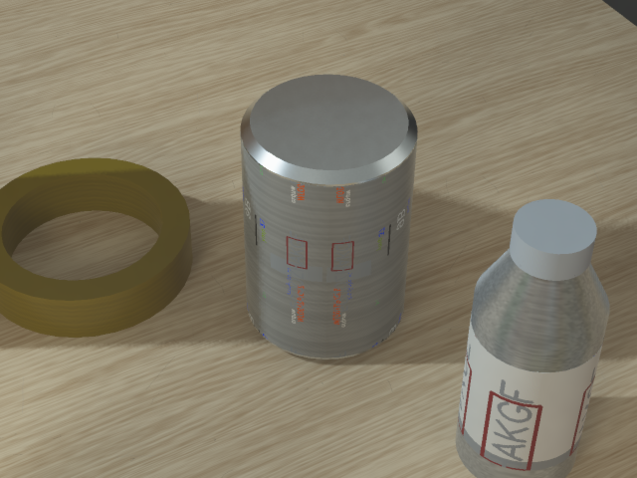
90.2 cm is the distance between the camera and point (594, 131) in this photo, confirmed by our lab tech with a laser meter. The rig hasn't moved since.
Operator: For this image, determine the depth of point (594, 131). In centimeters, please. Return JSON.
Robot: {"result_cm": 90.2}
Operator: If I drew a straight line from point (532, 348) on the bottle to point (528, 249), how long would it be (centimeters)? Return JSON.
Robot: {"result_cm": 4.9}
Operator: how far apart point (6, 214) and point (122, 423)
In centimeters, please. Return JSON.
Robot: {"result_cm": 16.3}
